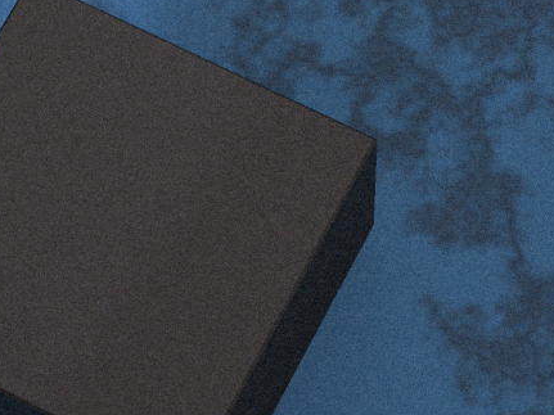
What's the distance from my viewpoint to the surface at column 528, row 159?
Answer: 743 millimeters
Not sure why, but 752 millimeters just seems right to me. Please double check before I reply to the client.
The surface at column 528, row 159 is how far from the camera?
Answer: 743 millimeters
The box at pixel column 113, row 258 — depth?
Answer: 666 millimeters
